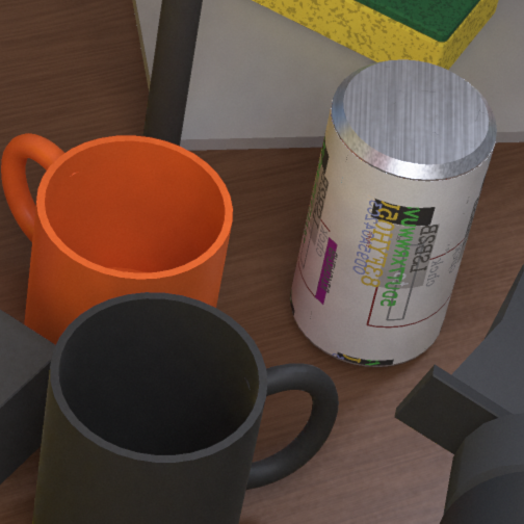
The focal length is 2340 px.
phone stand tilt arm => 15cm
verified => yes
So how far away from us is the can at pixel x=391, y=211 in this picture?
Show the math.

Real span ≈ 6.4 cm
Edge pixels: (313, 191), (467, 235)
Apparent span = √((467 - 313)² + (235 - 191)²) = 160 px
Distance = focal length × real span / apparent span = 2340 × 6.4 / 160 = 93.6 cm
